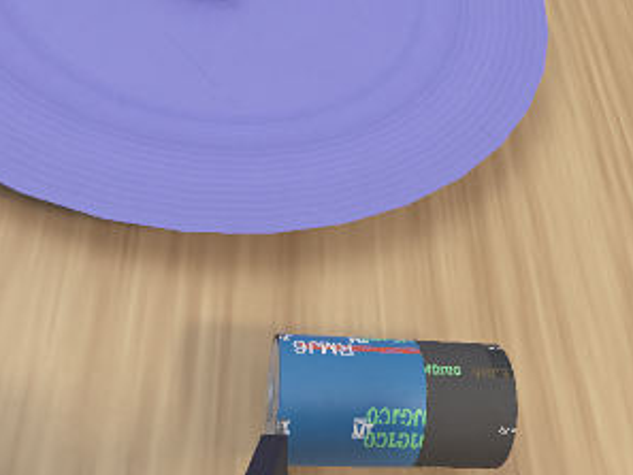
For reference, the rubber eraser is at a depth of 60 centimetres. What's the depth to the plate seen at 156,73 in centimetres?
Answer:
About 27.4 centimetres
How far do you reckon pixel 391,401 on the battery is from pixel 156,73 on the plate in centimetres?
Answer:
About 14.6 centimetres
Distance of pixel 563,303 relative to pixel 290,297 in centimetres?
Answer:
About 9.1 centimetres
